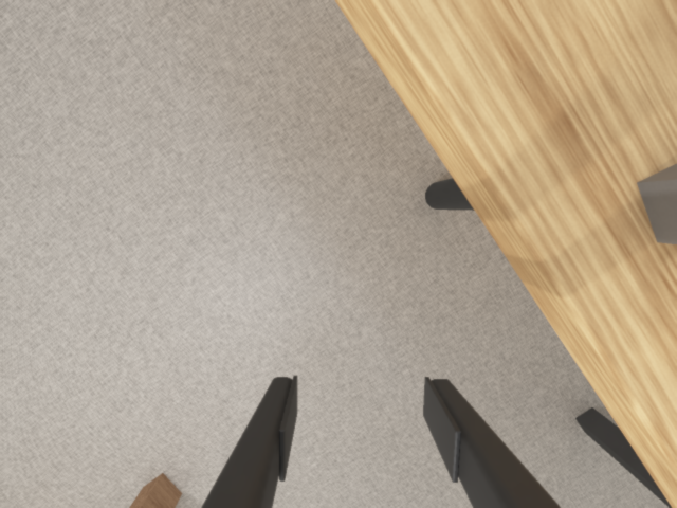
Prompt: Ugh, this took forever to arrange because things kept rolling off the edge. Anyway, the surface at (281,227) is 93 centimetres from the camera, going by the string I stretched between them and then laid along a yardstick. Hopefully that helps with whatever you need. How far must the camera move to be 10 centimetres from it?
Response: That would be 83 centimetres.

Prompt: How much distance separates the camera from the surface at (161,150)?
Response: The camera is 89.2 centimetres from the surface at (161,150).

